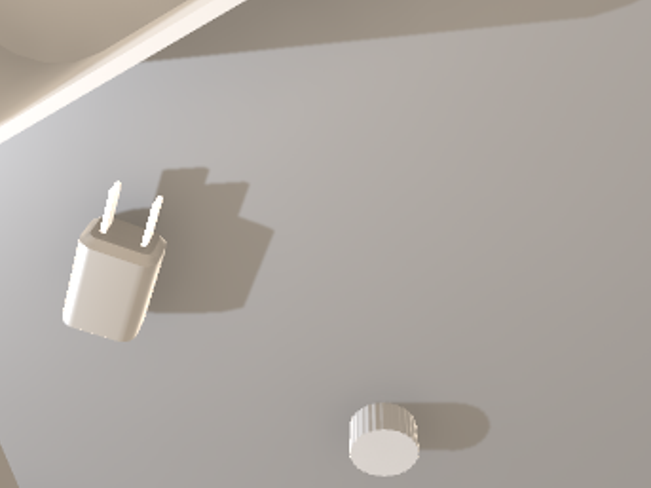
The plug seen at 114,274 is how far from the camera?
Approximately 19 centimeters
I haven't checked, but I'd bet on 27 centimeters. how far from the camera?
Approximately 19 centimeters
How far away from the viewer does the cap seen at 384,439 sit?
Approximately 23 centimeters
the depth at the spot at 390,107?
Approximately 17.7 centimeters
